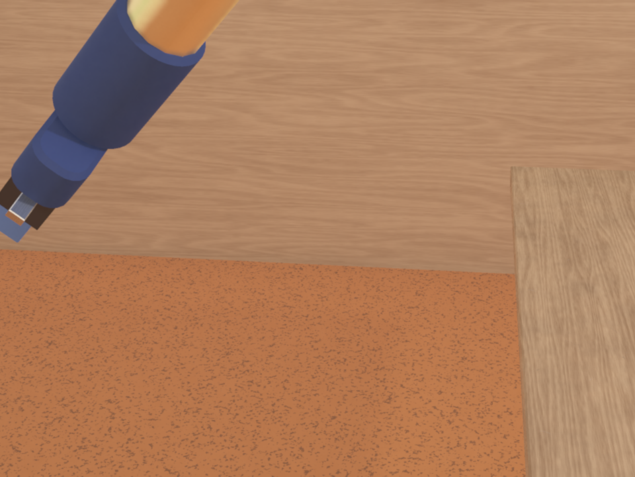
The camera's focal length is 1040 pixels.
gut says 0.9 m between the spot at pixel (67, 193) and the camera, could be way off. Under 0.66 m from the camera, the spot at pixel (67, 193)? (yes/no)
yes
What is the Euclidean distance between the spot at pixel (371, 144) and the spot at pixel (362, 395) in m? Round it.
0.98 m
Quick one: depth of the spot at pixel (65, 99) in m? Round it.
0.54 m
